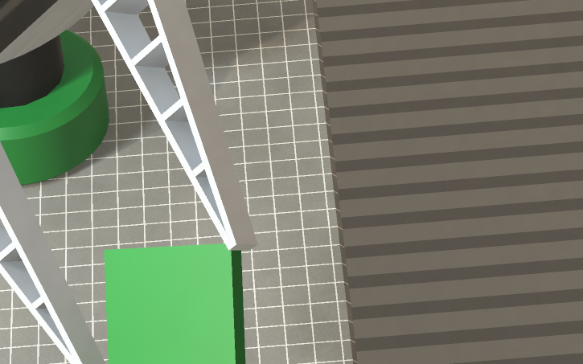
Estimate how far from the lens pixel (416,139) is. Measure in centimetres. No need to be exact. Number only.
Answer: 234
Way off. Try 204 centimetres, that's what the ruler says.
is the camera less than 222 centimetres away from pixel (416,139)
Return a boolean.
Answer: True
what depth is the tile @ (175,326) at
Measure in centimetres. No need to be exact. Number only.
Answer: 73
